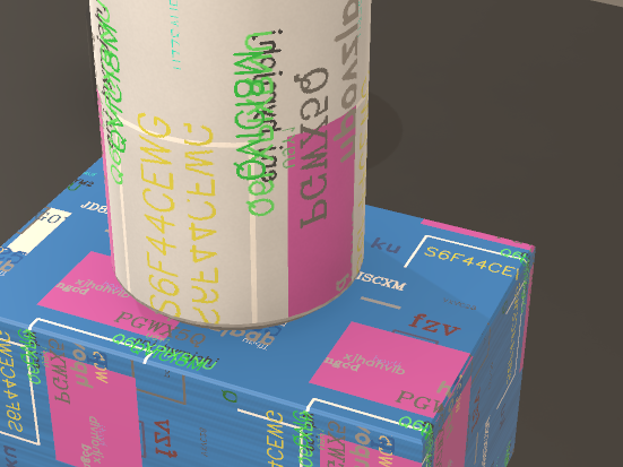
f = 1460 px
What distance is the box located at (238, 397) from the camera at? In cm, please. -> 34.7 cm
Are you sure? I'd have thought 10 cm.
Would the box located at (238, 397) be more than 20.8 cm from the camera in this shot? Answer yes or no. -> Yes
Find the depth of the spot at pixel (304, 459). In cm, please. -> 34.8 cm
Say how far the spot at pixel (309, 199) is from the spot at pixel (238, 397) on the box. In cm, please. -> 5 cm
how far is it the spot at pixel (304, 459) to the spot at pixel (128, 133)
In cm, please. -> 8.7 cm
